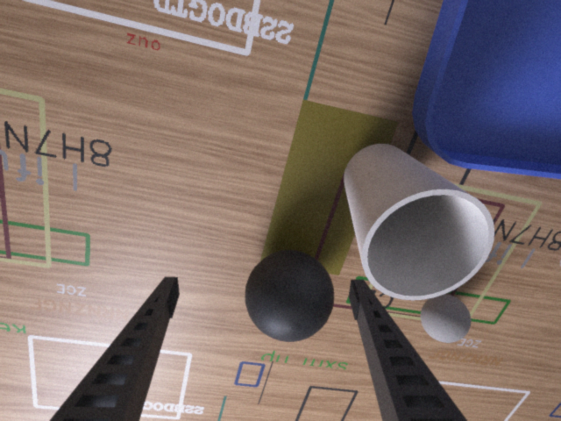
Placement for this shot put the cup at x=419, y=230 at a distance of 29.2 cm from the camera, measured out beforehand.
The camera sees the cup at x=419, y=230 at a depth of 29.2 cm.
